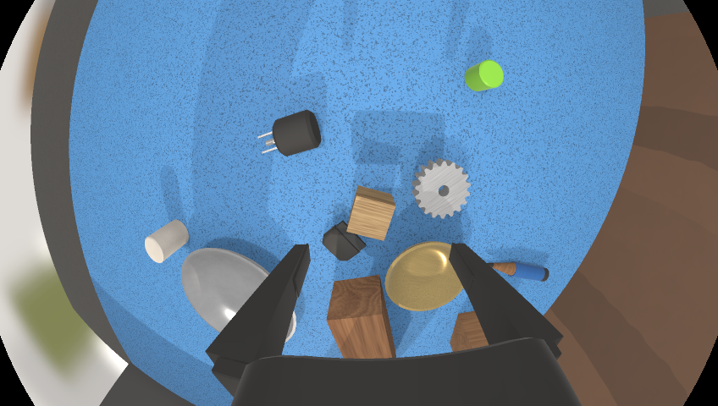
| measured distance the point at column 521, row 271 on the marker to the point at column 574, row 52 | 0.258 meters |
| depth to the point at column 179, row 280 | 0.258 meters |
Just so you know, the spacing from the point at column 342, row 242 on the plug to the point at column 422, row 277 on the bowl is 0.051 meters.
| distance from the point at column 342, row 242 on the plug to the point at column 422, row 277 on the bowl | 0.051 meters |
